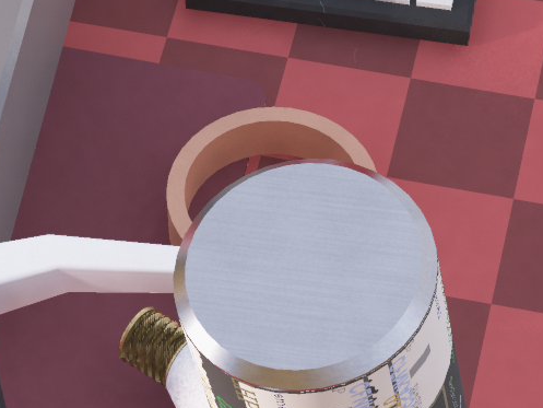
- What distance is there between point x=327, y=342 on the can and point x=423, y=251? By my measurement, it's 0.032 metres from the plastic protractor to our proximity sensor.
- 0.038 metres
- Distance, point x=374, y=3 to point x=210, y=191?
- 0.121 metres
